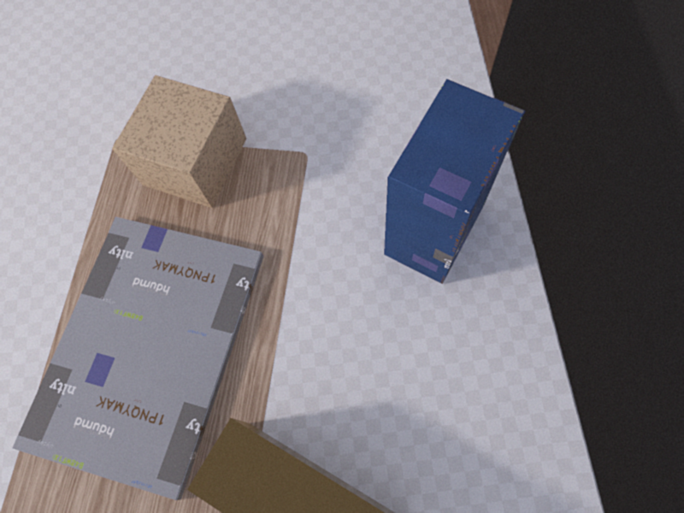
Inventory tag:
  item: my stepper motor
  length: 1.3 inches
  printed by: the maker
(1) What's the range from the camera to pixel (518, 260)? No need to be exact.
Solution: 21 inches
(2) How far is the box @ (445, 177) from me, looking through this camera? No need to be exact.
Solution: 15 inches
